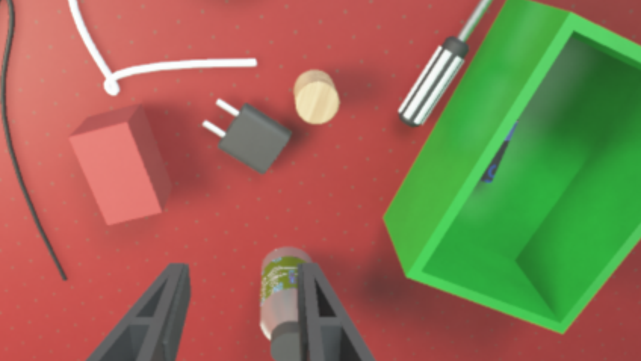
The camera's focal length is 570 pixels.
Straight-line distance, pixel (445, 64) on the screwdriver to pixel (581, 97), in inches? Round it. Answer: about 4 inches
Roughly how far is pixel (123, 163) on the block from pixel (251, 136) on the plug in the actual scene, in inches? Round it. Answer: about 4 inches
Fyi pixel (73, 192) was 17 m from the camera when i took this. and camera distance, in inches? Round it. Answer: About 17 inches, going by the photo. Is 17 m a typo?
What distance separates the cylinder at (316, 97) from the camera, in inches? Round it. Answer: about 15 inches
